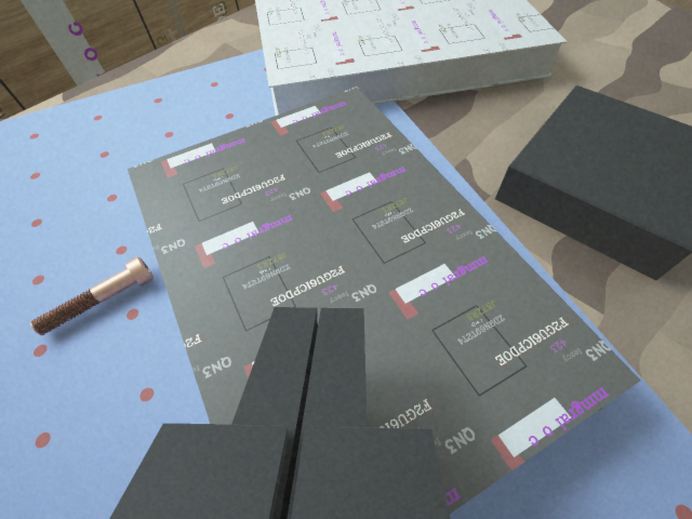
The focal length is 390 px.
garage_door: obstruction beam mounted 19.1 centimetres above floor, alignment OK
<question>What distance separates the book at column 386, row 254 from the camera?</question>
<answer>15.5 centimetres</answer>
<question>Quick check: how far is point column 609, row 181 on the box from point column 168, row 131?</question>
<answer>24.2 centimetres</answer>
